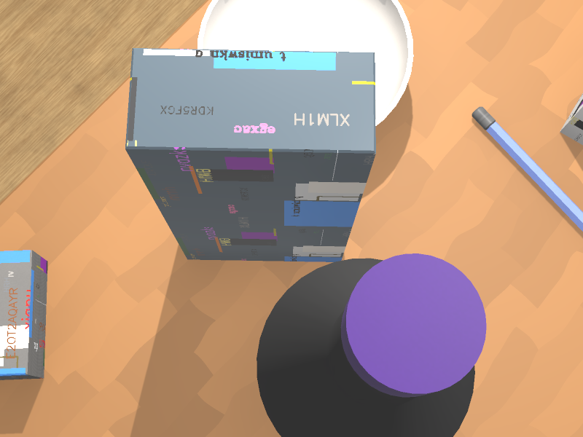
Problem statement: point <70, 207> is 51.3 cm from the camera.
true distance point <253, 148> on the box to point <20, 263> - 21.9 cm.
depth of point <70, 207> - 51.3 cm.
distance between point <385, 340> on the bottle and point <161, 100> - 16.4 cm.
